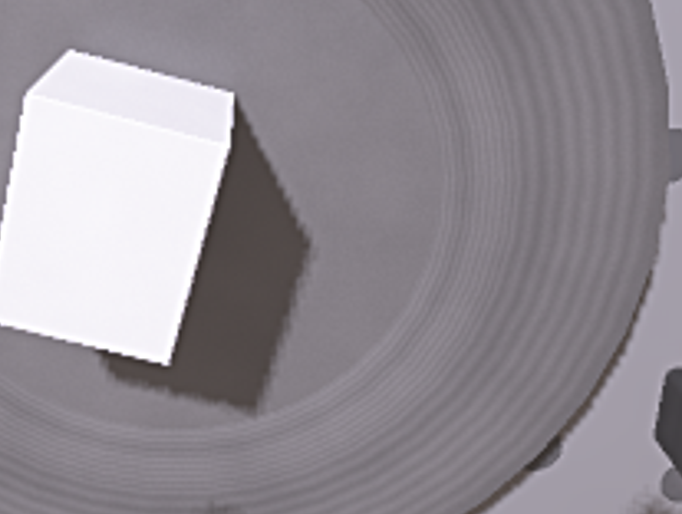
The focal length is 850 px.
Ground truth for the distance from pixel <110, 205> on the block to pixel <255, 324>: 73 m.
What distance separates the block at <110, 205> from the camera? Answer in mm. 164 mm
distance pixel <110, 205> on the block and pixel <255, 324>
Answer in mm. That 73 m doesn't fit this picture. I'd estimate 73 mm.
